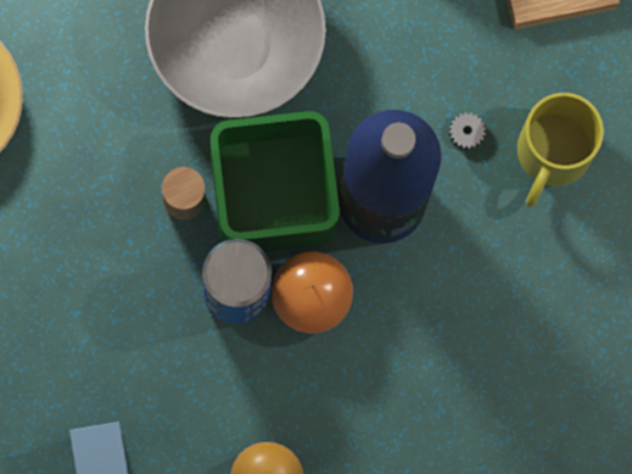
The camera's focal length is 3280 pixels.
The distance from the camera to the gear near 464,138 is 329 cm.
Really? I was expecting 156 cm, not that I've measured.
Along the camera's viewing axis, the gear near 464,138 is 329 cm out.
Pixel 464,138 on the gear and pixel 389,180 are 27 cm apart.
